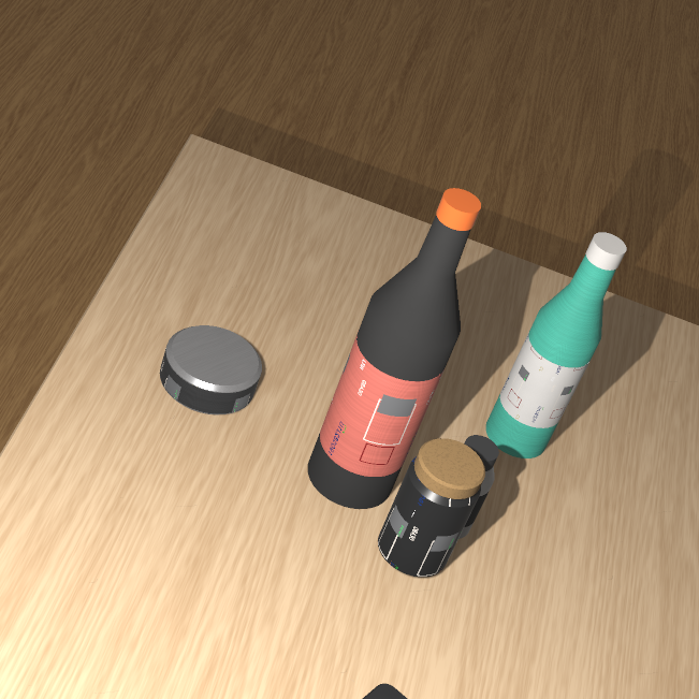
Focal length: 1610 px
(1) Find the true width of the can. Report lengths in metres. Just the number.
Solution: 0.08
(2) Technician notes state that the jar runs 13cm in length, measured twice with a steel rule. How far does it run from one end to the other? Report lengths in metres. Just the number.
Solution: 0.13
